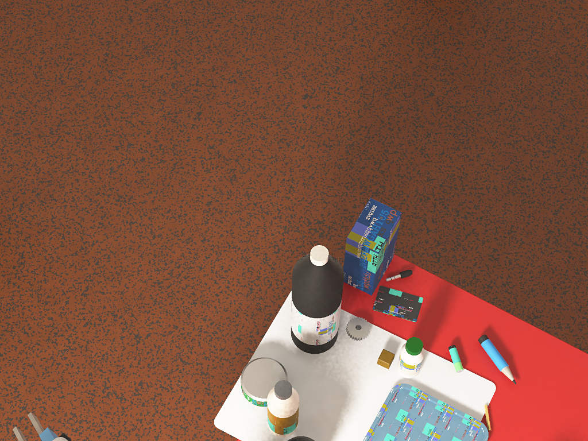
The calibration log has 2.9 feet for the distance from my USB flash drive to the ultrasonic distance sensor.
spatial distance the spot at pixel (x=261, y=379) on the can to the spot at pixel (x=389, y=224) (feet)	1.2
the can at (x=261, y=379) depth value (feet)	6.7
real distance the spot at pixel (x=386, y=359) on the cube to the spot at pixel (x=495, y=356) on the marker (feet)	0.7
